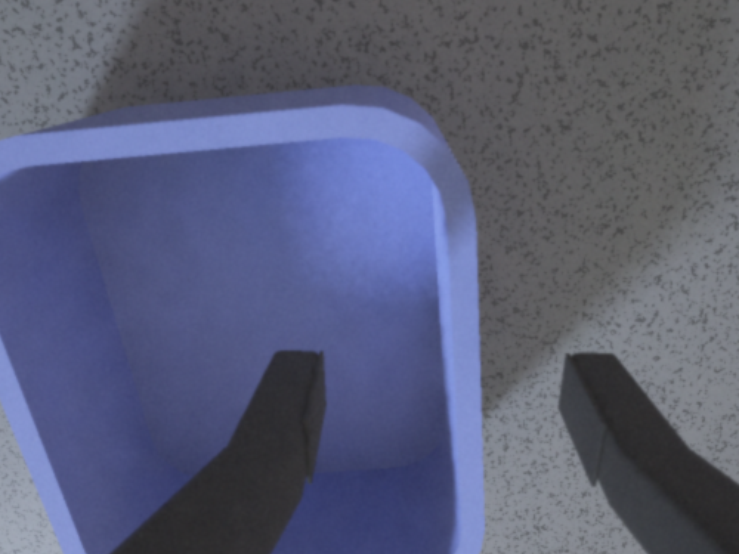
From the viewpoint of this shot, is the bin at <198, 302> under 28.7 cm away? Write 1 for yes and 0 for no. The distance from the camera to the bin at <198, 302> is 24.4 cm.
1
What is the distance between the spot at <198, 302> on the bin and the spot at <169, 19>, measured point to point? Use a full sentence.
The segment joining the spot at <198, 302> on the bin and the spot at <169, 19> has a length of 10.4 cm.
